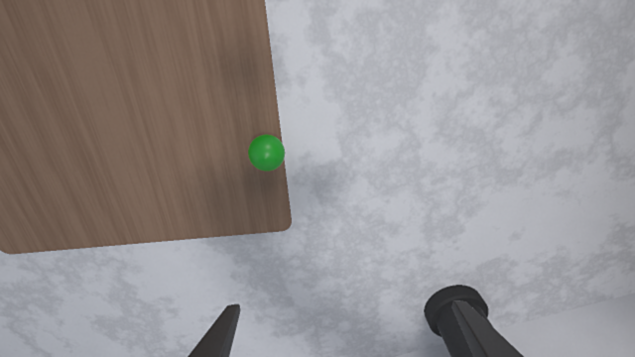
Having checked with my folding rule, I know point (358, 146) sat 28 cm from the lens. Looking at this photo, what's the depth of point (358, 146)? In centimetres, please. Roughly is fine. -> 28 cm
